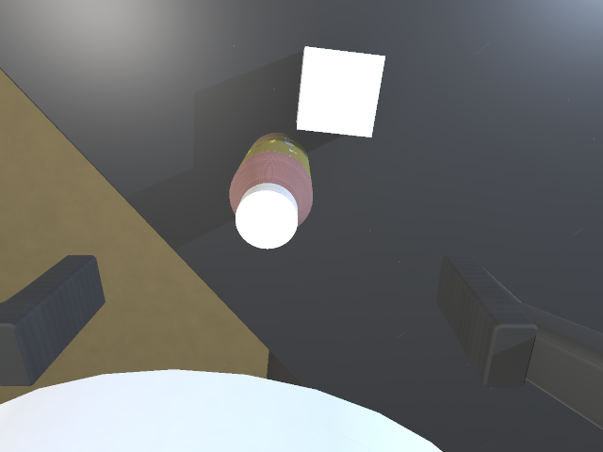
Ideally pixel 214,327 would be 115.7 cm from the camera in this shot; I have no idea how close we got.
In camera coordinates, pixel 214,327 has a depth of 132.9 cm.
